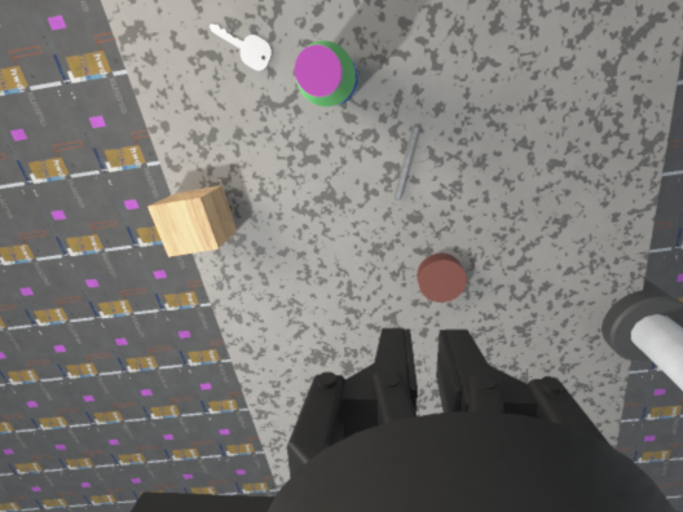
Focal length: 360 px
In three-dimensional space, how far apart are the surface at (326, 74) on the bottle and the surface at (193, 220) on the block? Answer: 0.196 m
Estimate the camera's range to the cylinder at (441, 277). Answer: 0.39 m
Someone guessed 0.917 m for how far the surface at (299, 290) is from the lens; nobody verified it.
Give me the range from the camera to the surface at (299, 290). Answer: 0.435 m
